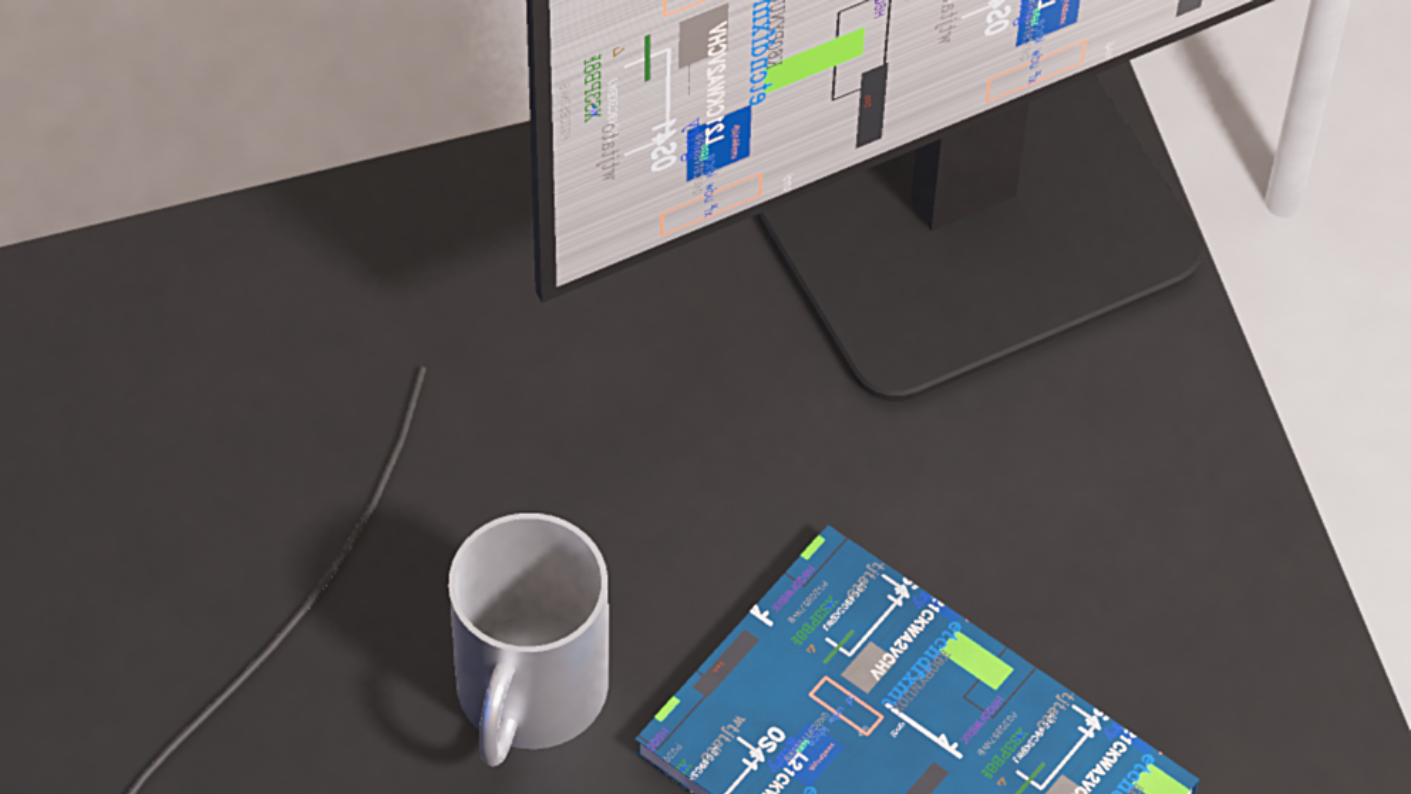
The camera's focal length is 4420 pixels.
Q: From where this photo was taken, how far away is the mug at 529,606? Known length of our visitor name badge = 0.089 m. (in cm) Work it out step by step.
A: Real size ≈ 13.0 cm
Endpoints: (527, 514), (531, 747)
Apparent size = √((531 − 527)² + (747 − 514)²) = 233 px
Distance from the camera = focal length × real size ÷ apparent size = 4420 × 13.0 ÷ 233 = 246.6 cm
